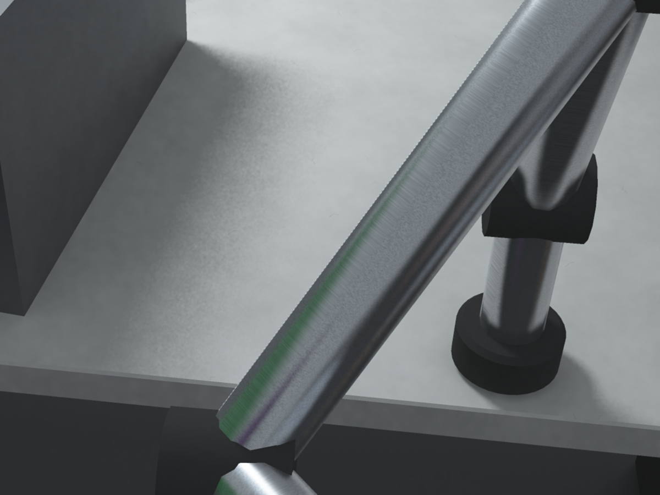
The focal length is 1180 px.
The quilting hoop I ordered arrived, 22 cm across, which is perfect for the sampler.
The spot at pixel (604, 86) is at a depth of 59 cm.
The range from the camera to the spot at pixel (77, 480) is 168 cm.
